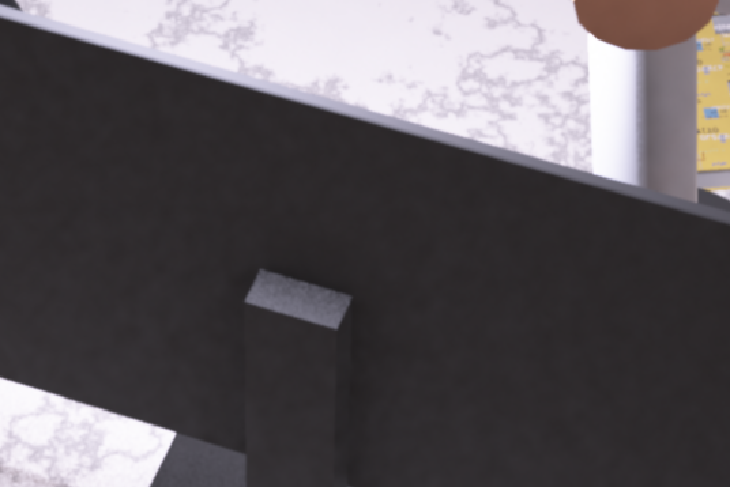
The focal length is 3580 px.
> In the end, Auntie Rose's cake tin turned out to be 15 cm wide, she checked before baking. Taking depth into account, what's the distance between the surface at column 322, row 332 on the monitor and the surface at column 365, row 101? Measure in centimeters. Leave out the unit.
50
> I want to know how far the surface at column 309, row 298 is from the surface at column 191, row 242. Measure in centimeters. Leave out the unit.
8
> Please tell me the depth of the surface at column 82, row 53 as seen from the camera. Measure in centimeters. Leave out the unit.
193
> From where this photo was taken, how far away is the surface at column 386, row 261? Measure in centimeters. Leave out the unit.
197
